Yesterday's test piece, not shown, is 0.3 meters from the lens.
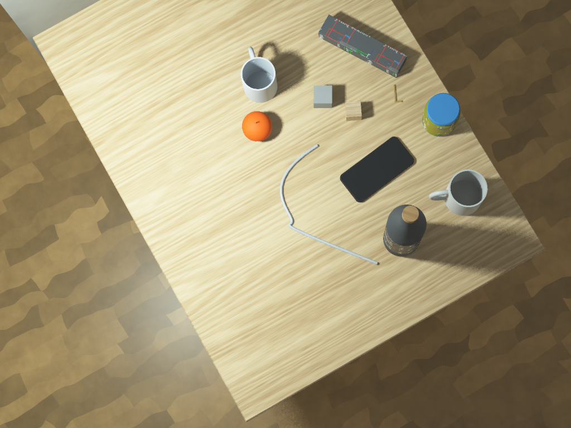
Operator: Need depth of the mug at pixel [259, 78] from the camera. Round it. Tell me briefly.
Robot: 2.7 meters, roughly.
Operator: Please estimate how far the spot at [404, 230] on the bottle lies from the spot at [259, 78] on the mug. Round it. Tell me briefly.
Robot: My estimate is 0.5 meters.
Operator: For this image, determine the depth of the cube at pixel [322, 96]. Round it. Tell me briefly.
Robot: Around 2.6 meters.
